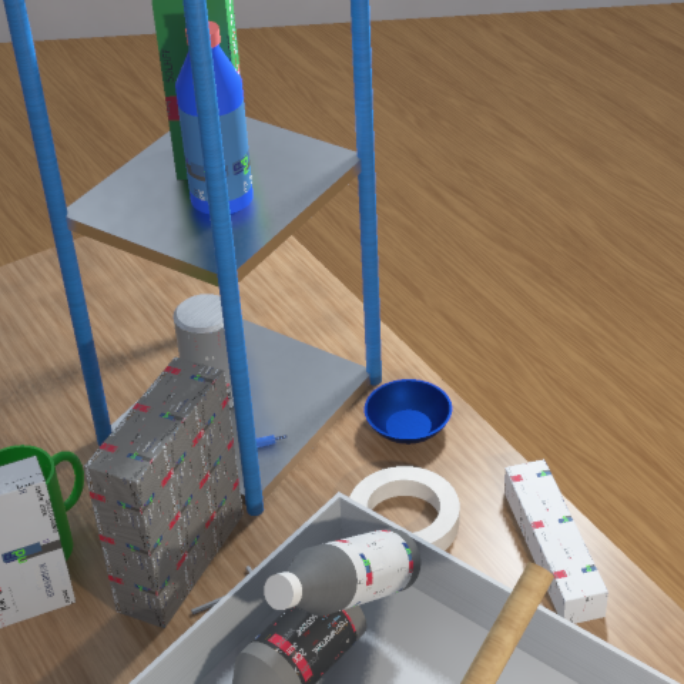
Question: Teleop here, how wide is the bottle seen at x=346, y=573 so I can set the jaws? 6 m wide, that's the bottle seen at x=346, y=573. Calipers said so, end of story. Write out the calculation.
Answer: 6 m can't be right, so I'll go by the picture.
Depth ≈ 125.7 cm
Endpoints: (332, 542), (351, 606)
Size in pixels = sqrt((351 - 332)^2 + (606 - 542)^2) = 67 px
Focal length ≈ 1440 px
Physical size = depth * size in pixels / focal length = 125.7 * 67 / 1440 = 5.8 cm
